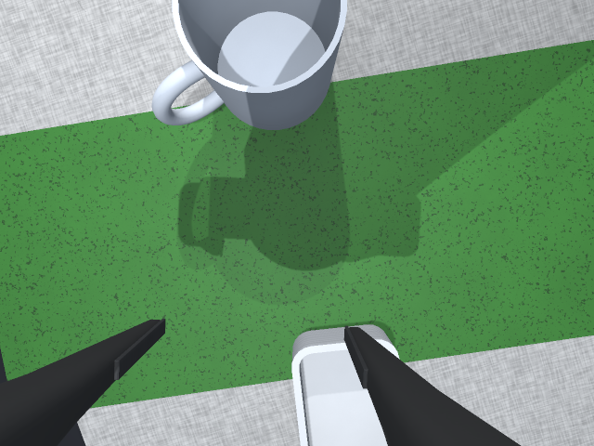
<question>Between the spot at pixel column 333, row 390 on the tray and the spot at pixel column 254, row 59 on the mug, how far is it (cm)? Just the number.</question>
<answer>24.7</answer>
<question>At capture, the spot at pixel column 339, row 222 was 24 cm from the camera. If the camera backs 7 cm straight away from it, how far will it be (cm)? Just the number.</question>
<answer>31</answer>
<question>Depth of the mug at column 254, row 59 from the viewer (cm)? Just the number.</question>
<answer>23</answer>
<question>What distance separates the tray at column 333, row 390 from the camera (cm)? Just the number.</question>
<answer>24.4</answer>
